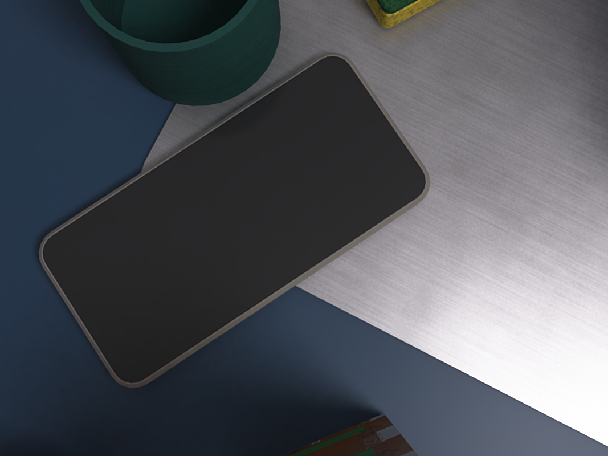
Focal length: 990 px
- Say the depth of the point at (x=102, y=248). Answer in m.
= 0.405
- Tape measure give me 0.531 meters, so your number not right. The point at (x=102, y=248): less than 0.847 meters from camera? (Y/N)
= Y
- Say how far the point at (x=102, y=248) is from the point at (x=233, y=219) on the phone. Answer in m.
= 0.072
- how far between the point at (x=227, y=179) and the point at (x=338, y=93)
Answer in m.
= 0.076
